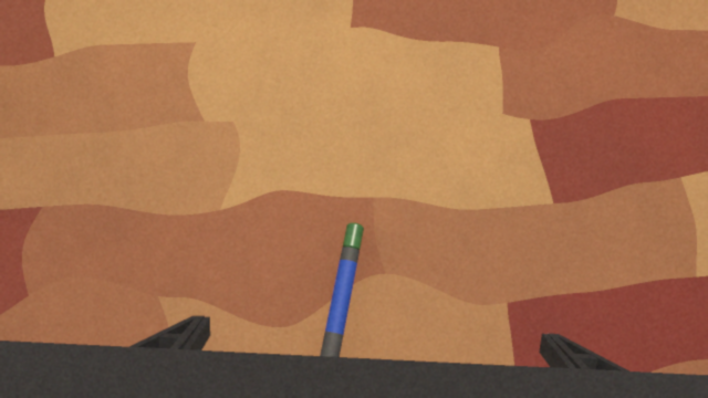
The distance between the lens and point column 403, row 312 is 230 mm.
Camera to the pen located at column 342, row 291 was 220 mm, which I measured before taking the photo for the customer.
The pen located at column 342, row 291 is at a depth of 220 mm.
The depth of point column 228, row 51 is 271 mm.
